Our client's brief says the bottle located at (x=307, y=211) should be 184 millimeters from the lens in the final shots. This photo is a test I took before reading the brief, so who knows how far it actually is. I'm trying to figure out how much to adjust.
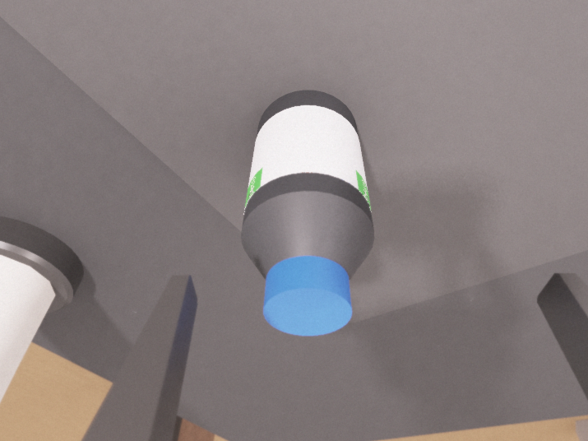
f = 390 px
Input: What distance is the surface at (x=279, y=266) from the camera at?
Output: 133 millimeters
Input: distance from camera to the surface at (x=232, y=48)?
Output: 177 millimeters
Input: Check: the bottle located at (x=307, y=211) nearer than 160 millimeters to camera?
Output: Yes
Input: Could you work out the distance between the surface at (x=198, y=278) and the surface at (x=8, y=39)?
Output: 188 millimeters
